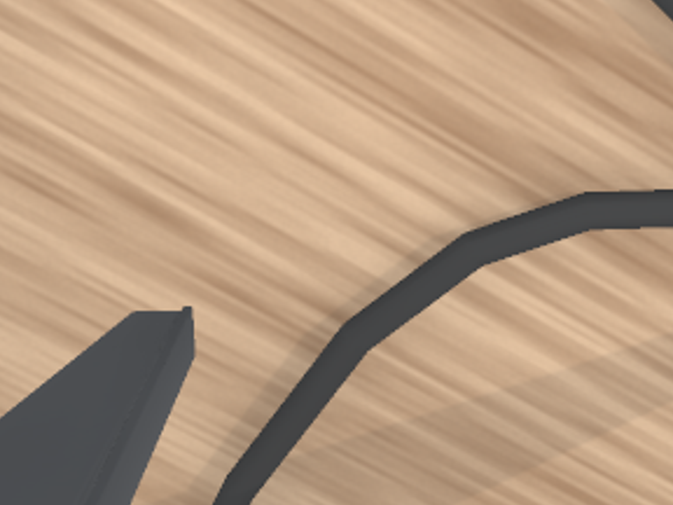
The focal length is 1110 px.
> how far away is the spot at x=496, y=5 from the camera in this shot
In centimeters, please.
13
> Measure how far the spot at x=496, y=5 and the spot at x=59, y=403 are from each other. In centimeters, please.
6.6
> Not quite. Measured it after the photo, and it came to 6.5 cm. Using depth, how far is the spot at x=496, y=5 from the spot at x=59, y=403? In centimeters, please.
6.5
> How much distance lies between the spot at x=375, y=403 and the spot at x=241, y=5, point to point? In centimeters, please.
5.7
